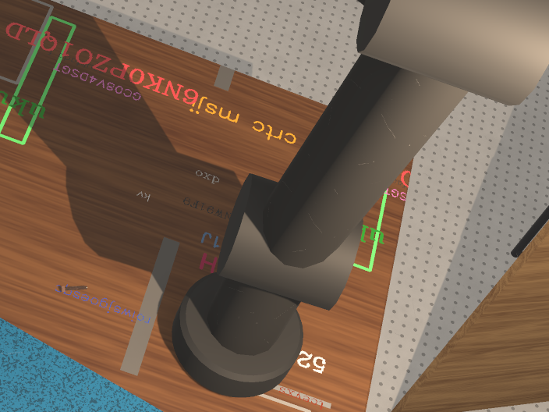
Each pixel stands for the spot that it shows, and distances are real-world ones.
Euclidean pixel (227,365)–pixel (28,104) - 31.3 centimetres
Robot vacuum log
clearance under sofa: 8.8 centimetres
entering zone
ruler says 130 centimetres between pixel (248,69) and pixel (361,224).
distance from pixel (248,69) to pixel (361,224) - 130 centimetres
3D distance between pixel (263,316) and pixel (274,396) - 10.3 centimetres
